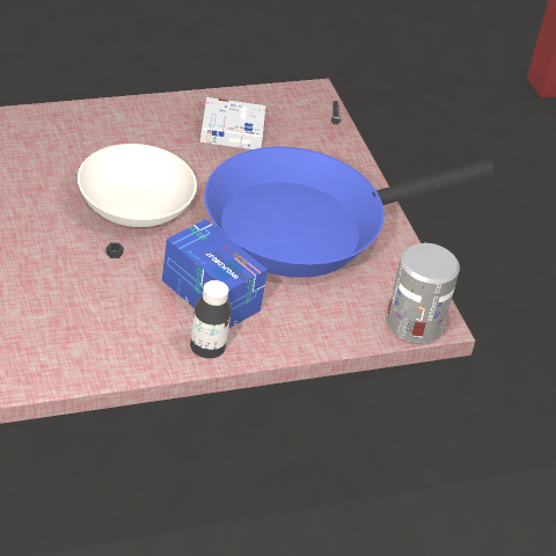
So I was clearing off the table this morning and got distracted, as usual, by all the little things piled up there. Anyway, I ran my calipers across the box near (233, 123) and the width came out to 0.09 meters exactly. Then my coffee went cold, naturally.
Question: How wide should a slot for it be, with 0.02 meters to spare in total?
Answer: 0.11 meters

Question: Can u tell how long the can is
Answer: Approximately 0.13 meters

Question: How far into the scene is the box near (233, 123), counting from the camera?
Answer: Approximately 2.48 meters

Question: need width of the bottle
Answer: Approximately 0.04 meters

